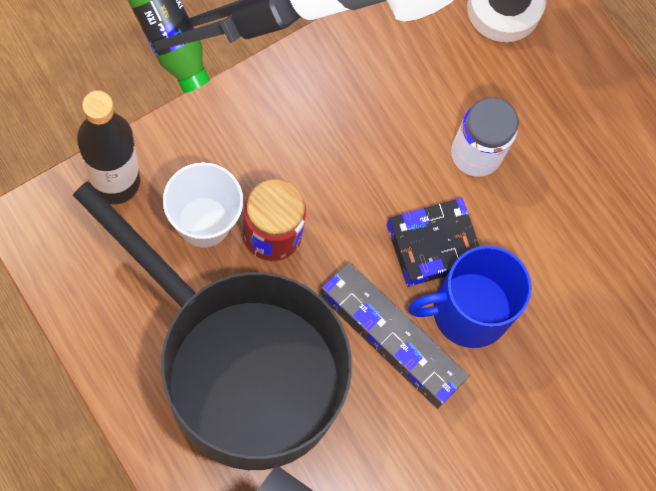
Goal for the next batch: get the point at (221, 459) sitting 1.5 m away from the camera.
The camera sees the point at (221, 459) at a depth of 1.48 m.
